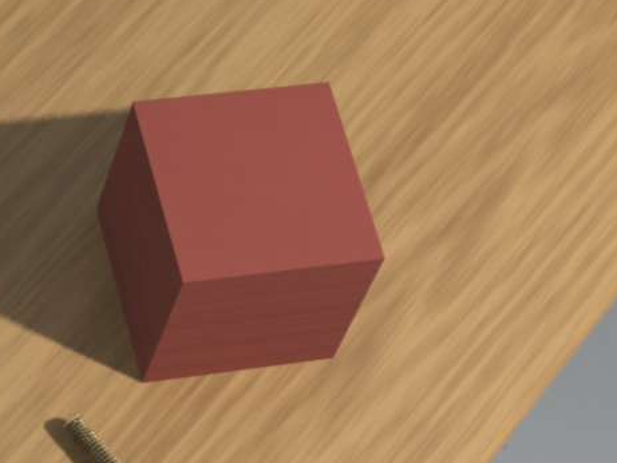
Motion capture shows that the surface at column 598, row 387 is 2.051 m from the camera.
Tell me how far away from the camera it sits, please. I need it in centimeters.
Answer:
205.1 centimeters
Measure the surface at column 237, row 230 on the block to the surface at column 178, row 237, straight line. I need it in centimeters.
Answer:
2 centimeters
